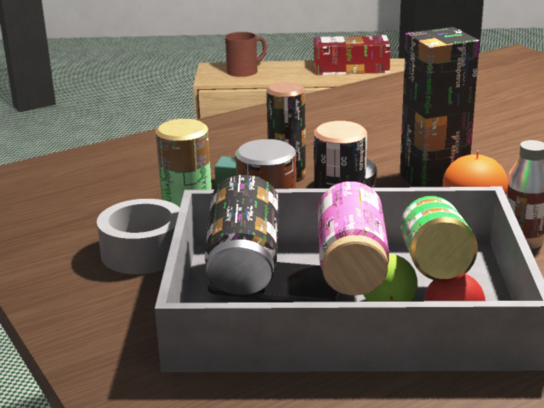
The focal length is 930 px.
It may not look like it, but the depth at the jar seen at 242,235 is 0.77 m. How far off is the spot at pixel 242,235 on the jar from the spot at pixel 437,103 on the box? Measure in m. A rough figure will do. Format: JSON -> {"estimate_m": 0.3}
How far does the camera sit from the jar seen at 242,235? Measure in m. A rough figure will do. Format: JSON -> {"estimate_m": 0.77}
